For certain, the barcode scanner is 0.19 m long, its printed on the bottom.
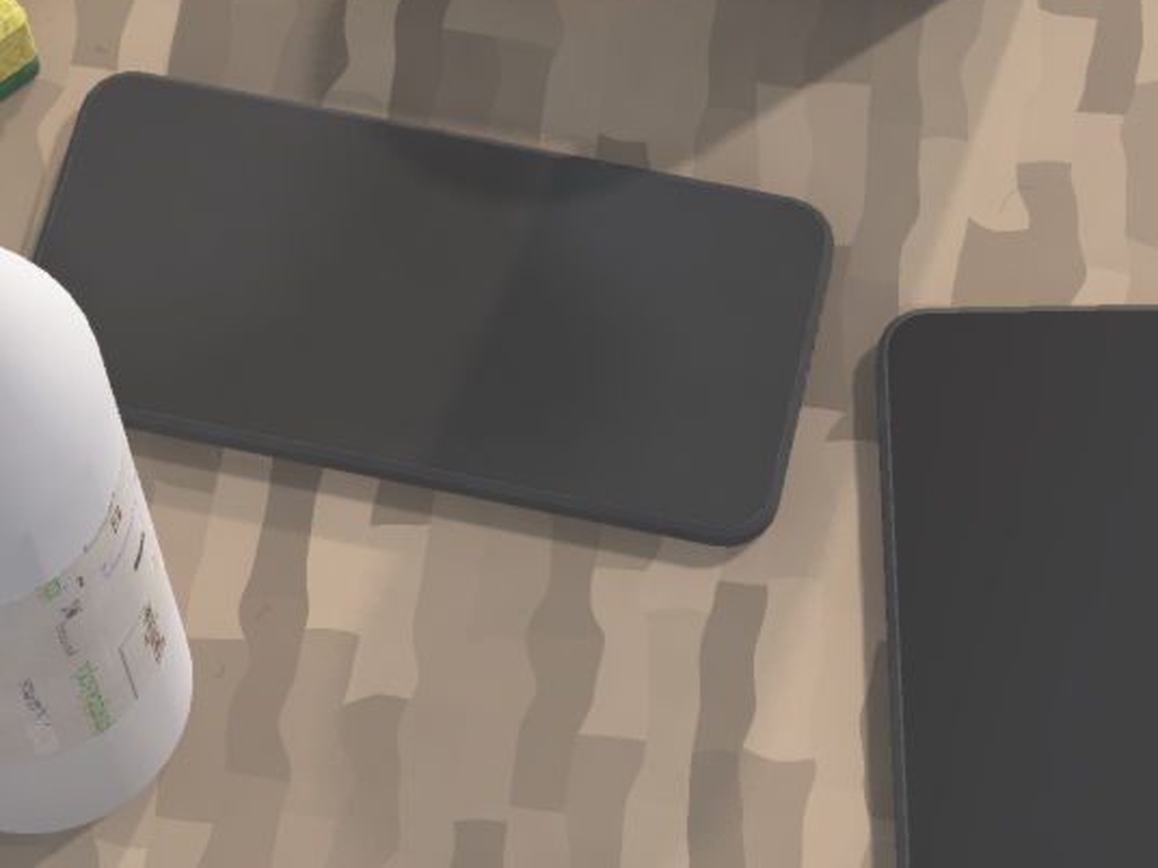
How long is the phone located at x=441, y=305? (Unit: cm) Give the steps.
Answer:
Distance from the camera ~ 82.1 cm
Endpoints: (43, 229), (805, 382)
Apparent span = sqrt((805 - 43)**2 + (382 - 229)**2) = 777 px
Focal length ~ 4060 px
Real span = distance from the camera * apparent span / focal length = 82.1 * 777 / 4060 = 15.7 cm
